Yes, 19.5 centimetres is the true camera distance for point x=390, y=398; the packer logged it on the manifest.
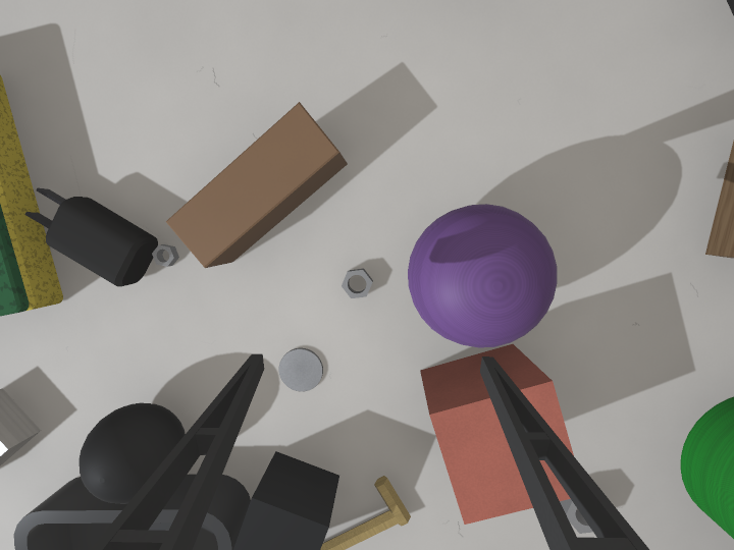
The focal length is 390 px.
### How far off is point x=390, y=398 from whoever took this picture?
19.5 centimetres

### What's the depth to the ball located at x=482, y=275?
roughly 12.9 centimetres

